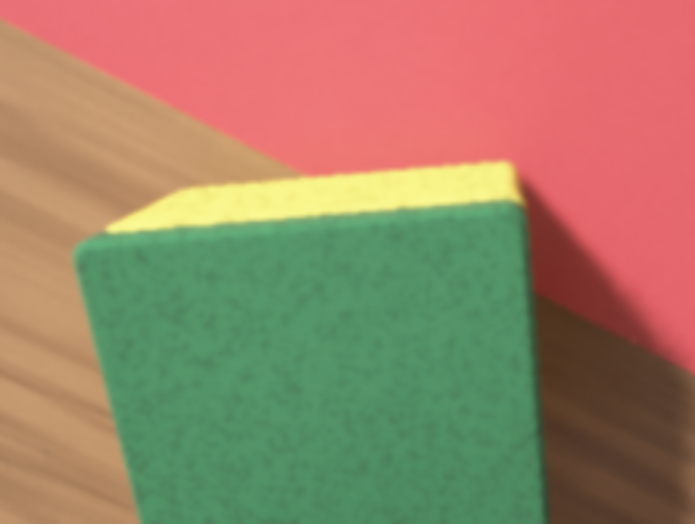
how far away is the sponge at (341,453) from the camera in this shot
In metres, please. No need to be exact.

0.1 meters.

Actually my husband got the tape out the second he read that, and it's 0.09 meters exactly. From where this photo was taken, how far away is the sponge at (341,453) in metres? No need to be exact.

0.09 meters.

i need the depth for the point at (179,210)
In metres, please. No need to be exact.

0.1 meters.

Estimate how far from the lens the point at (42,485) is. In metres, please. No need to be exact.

0.14 meters.

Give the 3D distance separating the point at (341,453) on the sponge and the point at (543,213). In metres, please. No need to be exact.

0.04 meters.

